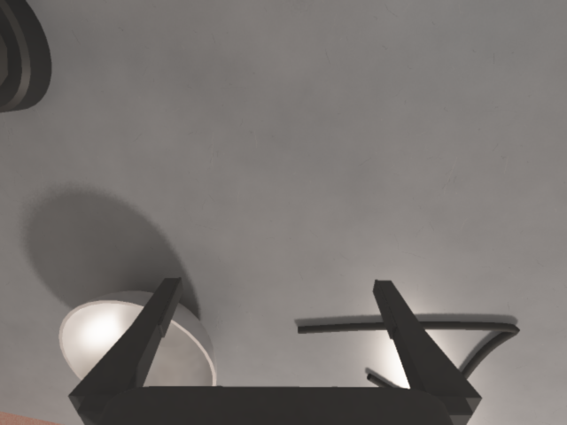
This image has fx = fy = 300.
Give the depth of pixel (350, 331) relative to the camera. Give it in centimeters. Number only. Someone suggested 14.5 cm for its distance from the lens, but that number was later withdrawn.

28

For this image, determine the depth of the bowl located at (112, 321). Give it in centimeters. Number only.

30.3

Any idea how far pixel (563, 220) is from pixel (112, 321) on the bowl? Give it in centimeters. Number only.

39.1

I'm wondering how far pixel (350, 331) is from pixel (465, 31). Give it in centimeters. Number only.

24.2

